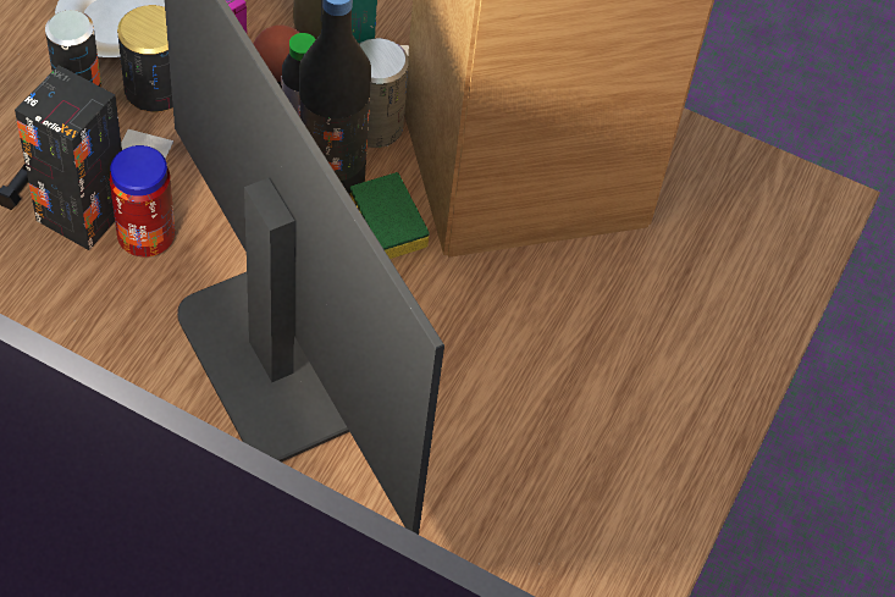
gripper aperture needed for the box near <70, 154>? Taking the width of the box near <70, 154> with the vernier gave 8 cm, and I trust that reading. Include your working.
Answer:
Real size = 8.0 cm (given)
There's nothing to calculate: the width is 8.0 cm.
